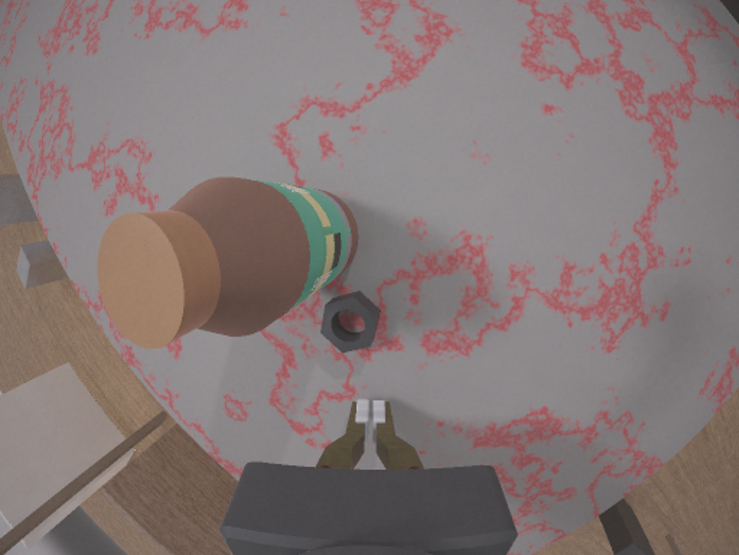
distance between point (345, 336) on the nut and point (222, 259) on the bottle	106 millimetres
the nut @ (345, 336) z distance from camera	172 millimetres
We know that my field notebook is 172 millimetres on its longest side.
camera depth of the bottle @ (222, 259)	74 millimetres
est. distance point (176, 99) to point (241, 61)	50 millimetres
